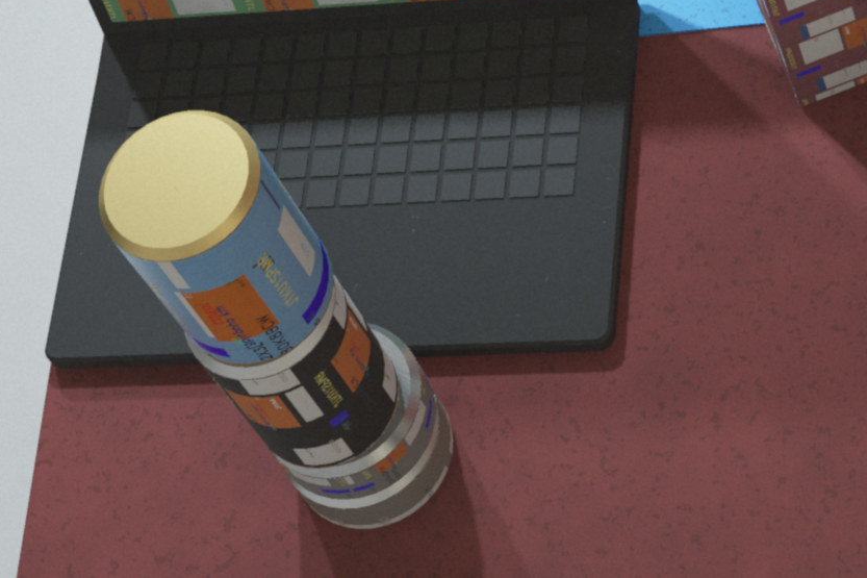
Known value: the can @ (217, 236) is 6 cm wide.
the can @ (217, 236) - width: 6 cm.
